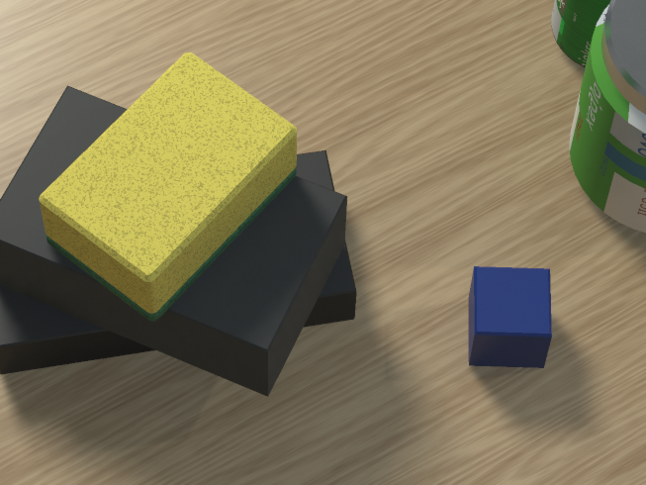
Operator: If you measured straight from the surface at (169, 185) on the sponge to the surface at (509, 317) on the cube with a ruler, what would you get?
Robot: Roughly 0.16 metres.
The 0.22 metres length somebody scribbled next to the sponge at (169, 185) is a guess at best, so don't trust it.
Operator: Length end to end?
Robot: close to 0.1 metres
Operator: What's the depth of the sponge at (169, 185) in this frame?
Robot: Roughly 0.87 metres.
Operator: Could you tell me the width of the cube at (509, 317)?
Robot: Approximately 0.03 metres.
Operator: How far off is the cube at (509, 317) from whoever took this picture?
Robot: Close to 0.93 metres.
